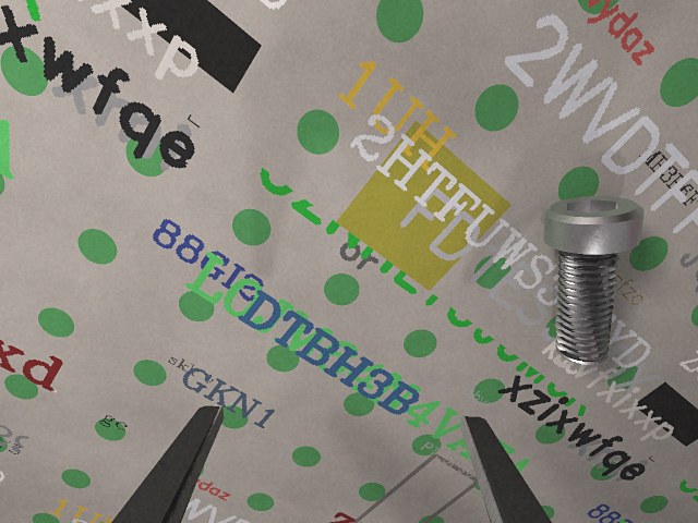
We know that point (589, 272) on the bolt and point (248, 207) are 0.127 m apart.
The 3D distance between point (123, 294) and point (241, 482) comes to 0.121 m.
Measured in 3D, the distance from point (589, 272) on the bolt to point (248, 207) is 0.127 m.
